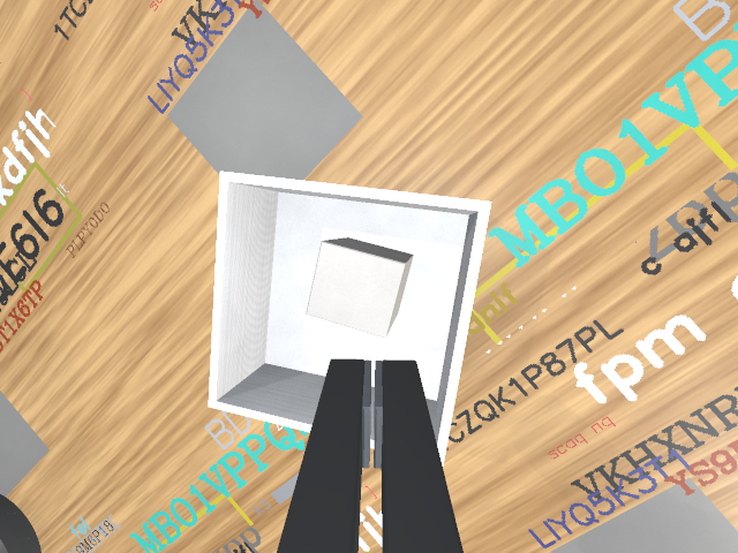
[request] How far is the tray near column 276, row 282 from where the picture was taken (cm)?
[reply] Looks like 18.9 centimeters.
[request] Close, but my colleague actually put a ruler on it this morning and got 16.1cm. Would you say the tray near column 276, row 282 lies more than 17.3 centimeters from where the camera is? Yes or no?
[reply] No
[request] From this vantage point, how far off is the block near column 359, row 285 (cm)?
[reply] The depth is 11.7 centimeters.
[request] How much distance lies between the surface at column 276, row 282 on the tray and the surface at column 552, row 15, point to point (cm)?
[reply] 15.1 centimeters
